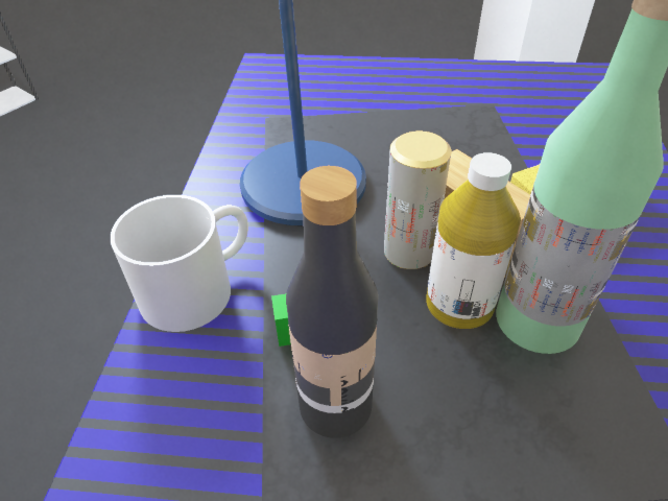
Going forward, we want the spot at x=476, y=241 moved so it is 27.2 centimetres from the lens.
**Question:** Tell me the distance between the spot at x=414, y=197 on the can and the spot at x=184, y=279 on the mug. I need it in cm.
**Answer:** About 21.1 centimetres

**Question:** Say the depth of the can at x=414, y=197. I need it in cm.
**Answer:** About 49.1 centimetres

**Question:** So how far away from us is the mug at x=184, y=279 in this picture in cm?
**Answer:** About 46.9 centimetres

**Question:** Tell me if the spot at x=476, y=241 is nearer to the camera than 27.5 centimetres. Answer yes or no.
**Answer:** No

